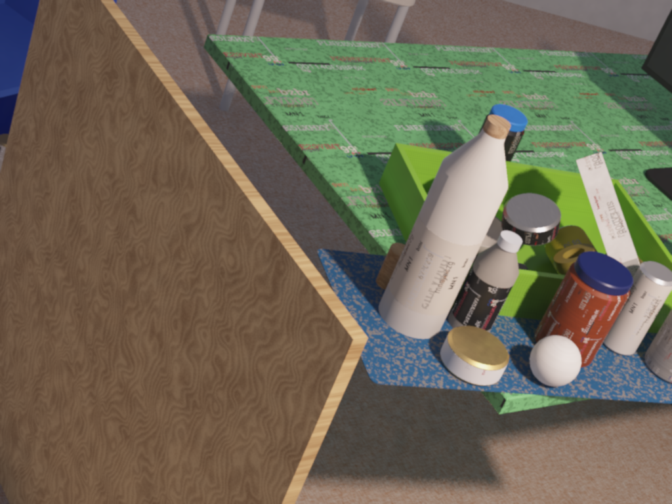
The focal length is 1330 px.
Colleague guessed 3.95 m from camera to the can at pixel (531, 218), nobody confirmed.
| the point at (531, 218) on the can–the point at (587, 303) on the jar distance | 0.23 m |
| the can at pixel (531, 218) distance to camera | 1.94 m |
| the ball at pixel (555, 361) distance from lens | 1.71 m |
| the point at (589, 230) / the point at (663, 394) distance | 0.39 m |
